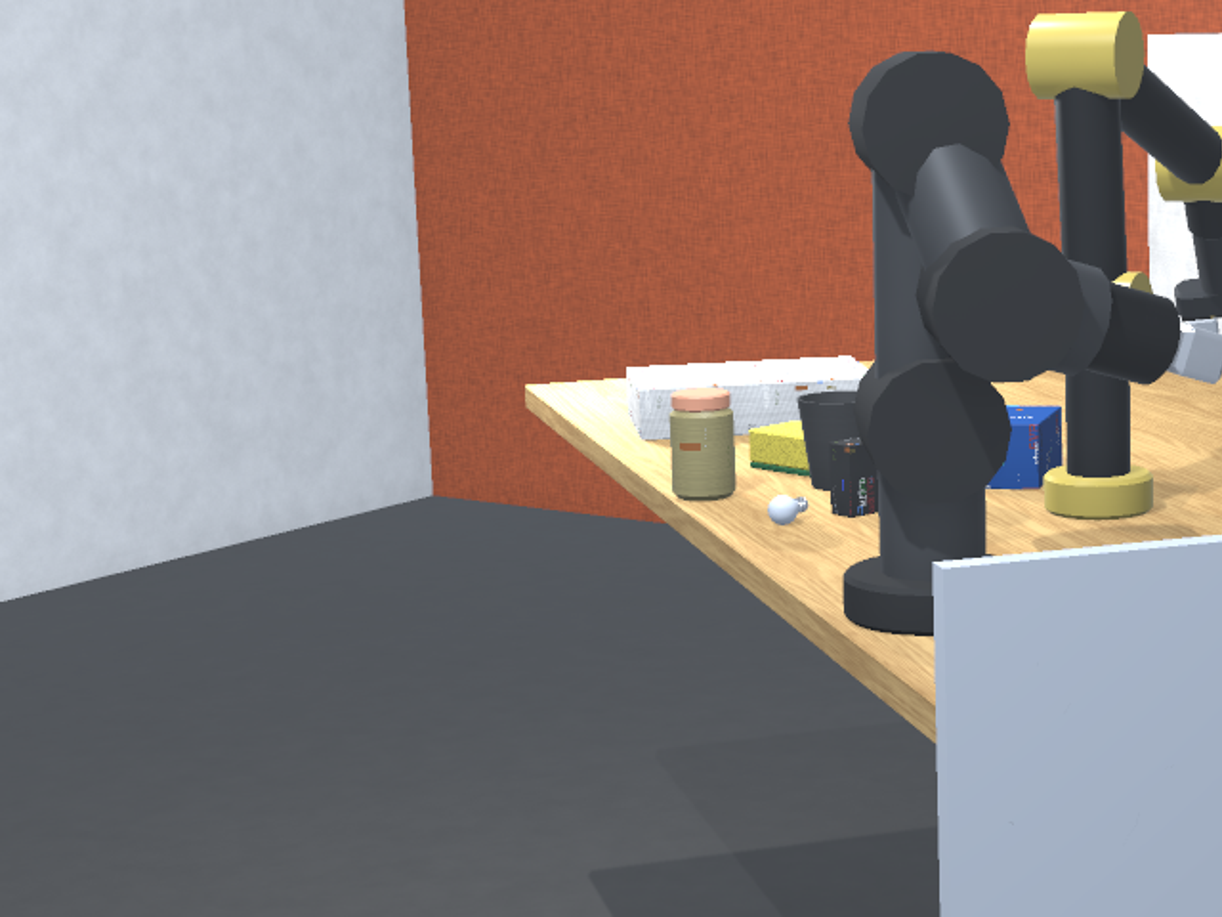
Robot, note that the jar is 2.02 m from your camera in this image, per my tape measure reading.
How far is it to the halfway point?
1.01 m.

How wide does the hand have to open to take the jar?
0.05 m.

